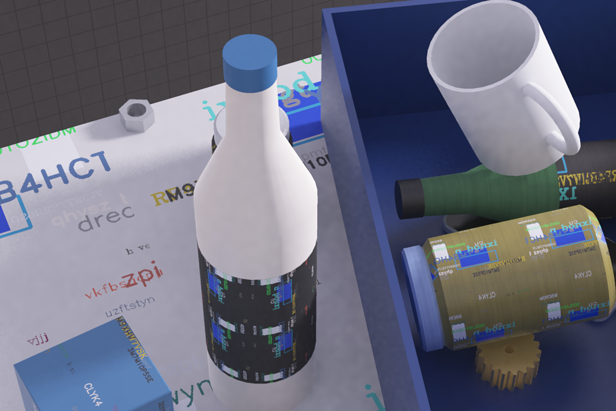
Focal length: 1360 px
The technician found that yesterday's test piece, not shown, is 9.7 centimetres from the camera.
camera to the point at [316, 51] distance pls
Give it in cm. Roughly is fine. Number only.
146
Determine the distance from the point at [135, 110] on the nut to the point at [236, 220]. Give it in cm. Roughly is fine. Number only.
37
